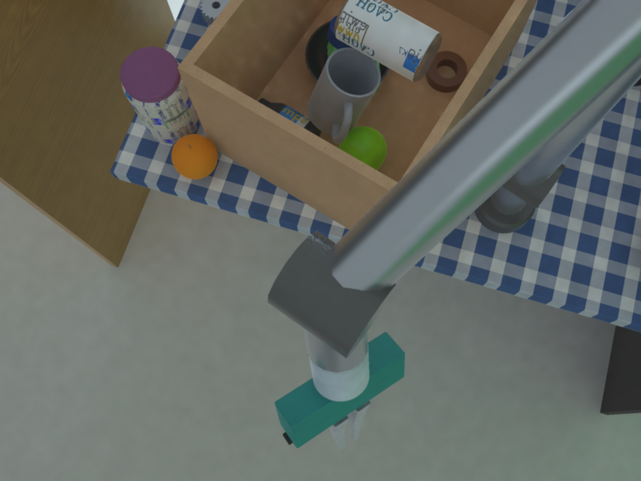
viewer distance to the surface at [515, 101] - 38.2 centimetres
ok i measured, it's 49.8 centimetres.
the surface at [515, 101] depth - 49.8 centimetres
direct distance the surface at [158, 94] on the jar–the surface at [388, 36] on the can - 38.9 centimetres
